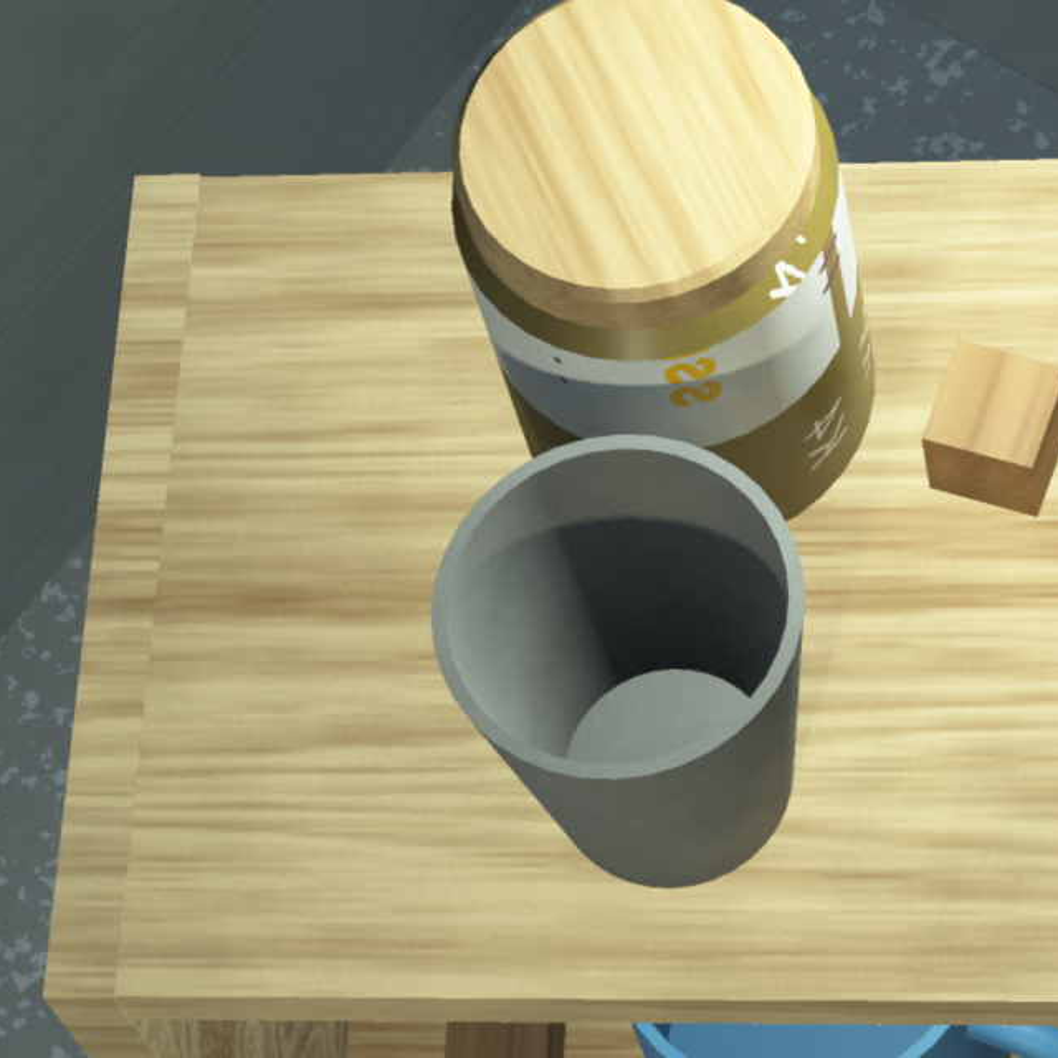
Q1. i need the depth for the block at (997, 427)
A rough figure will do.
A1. Around 91 centimetres

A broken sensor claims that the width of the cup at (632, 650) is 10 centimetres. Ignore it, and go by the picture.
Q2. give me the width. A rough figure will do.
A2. Around 7 centimetres

